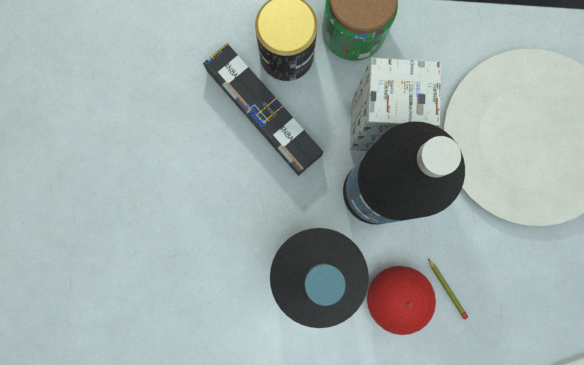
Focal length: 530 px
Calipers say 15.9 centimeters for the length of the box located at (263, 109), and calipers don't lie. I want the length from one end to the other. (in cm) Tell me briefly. 15.9 centimeters, as you mentioned.
